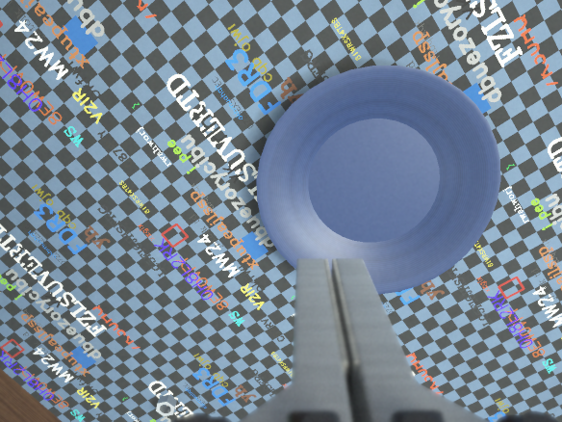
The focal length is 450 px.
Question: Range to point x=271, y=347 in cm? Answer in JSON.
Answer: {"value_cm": 39.6}

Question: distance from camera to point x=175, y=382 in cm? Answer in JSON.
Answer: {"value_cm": 41.4}

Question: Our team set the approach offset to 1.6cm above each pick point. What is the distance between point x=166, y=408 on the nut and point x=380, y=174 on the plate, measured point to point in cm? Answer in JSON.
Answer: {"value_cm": 29}

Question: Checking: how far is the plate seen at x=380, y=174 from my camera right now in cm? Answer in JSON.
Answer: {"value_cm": 32.9}

